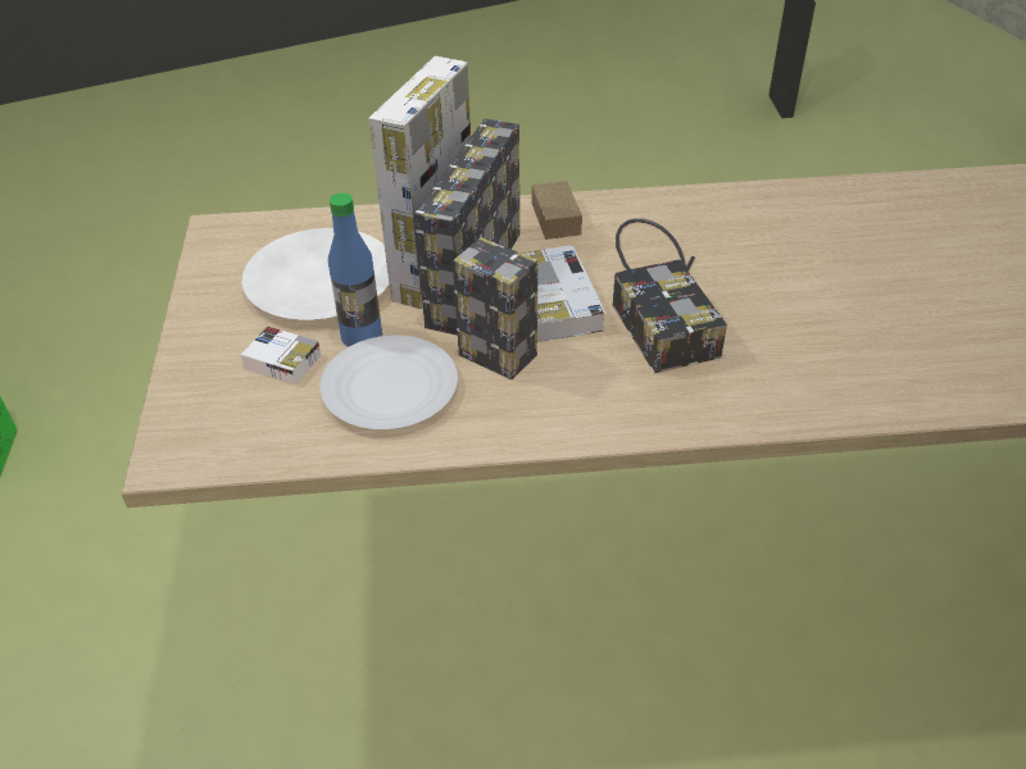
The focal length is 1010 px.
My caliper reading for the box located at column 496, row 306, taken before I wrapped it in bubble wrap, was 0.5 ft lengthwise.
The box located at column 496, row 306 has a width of 0.3 ft.
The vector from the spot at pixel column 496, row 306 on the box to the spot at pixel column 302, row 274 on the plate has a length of 1.1 ft.
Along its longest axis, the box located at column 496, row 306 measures 0.5 ft.
